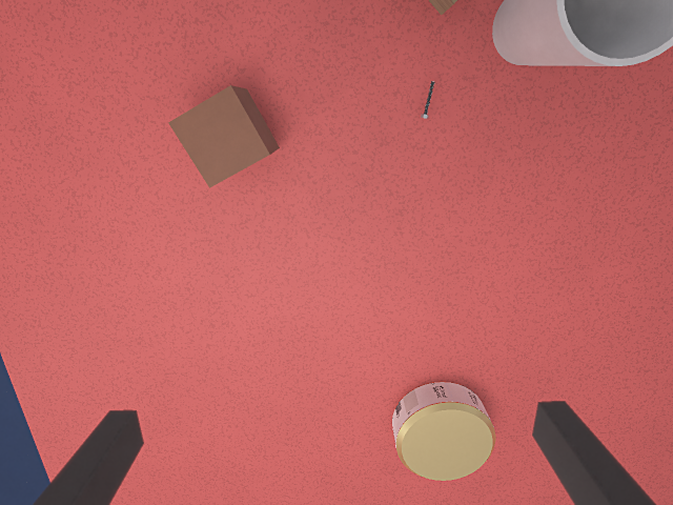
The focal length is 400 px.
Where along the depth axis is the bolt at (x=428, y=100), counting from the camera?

278 millimetres

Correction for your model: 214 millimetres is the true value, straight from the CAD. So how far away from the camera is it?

214 millimetres

